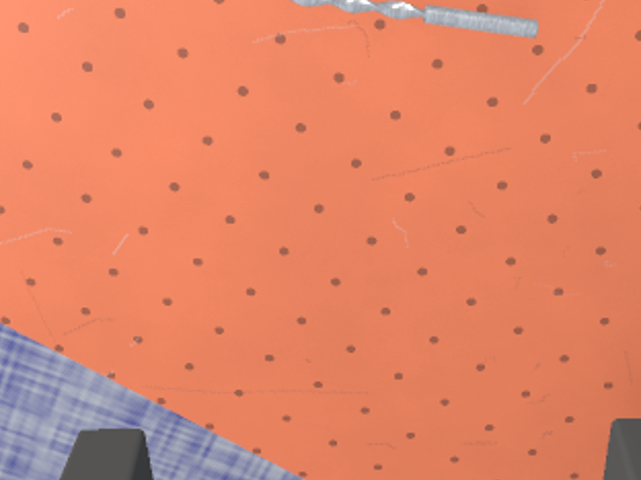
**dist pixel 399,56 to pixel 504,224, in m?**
It comes to 0.071m.

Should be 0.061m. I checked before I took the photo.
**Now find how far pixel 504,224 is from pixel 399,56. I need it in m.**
0.061m, going by the figure you gave.

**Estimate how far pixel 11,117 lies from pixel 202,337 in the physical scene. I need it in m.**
0.09m

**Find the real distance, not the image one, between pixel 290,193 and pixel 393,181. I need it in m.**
I get 0.03m.

